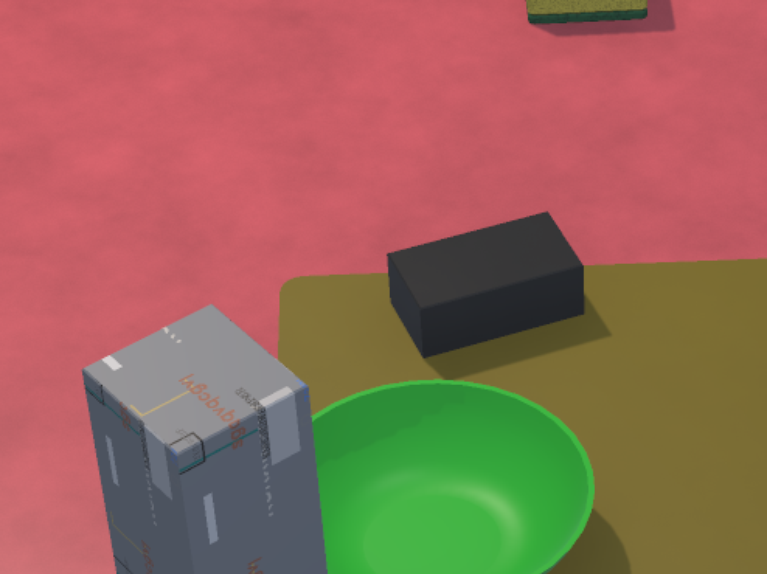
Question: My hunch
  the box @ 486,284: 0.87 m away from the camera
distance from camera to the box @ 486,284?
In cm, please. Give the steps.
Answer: True span ≈ 5.8 cm
Edges: (472, 232), (500, 335)
Span in pixels = √((500 - 472)² + (335 - 232)²) = 107 px
Focal length ≈ 3060 px
Distance = focal length × true span / span in pixels = 3060 × 5.8 / 107 = 165.9 cm
